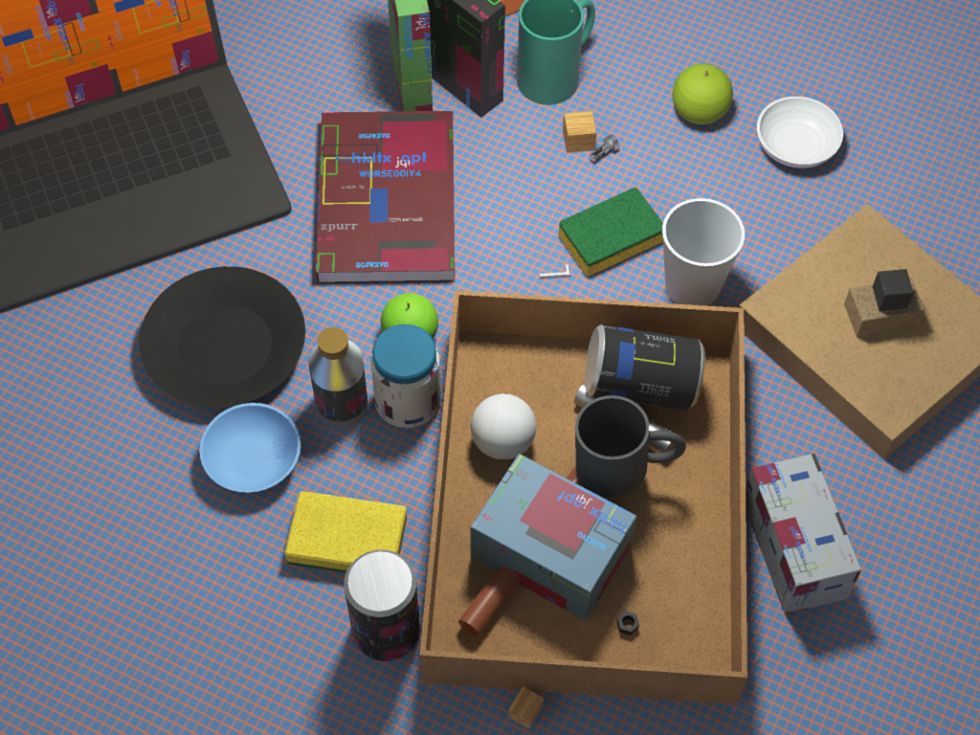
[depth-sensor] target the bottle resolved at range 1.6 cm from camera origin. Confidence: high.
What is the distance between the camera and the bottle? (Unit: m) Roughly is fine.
Roughly 1.6 metres. The 1.6 cm figure must have the wrong number or unit.
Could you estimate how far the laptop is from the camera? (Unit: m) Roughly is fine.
1.9 metres.
